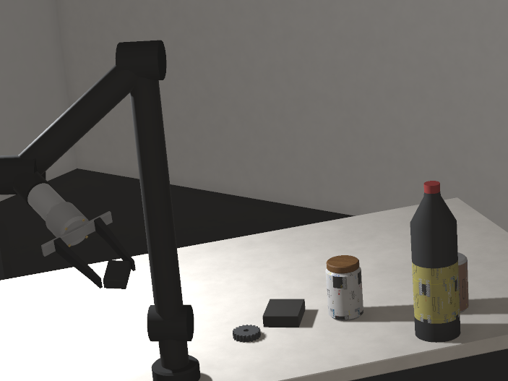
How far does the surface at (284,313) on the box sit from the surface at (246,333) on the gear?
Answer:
0.1 m.
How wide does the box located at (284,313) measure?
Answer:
0.08 m.
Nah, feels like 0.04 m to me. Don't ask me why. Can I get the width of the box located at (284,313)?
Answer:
0.08 m.
